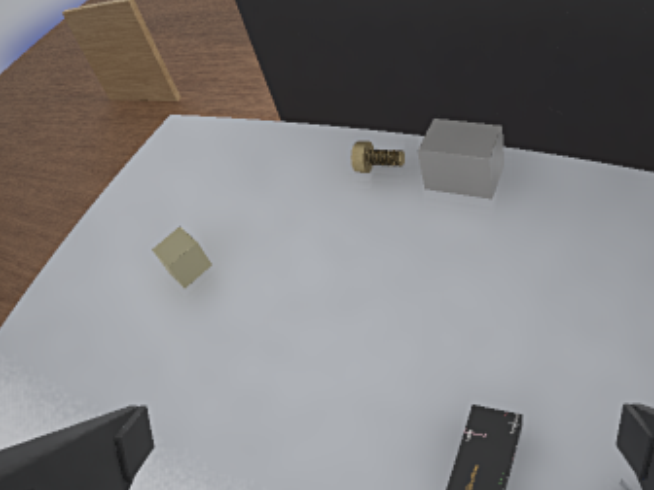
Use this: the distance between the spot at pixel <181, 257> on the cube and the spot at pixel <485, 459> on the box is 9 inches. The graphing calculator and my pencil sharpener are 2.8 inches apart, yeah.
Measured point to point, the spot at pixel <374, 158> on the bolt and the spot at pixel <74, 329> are 10 inches apart.
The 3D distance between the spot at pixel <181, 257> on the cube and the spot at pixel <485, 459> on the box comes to 9 inches.
